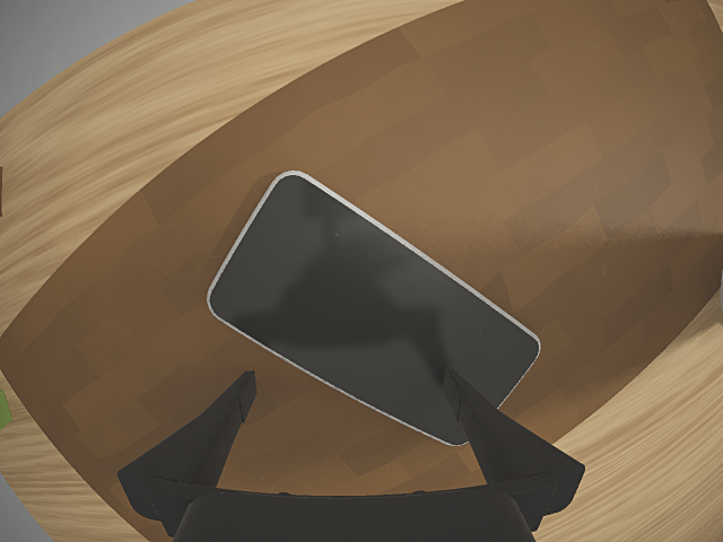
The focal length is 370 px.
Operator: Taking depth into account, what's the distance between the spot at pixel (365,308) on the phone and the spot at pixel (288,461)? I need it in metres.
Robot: 0.103 m
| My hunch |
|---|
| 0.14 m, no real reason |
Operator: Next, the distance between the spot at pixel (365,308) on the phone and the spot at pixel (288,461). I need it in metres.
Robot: 0.103 m
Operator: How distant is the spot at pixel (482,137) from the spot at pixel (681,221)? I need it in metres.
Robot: 0.163 m
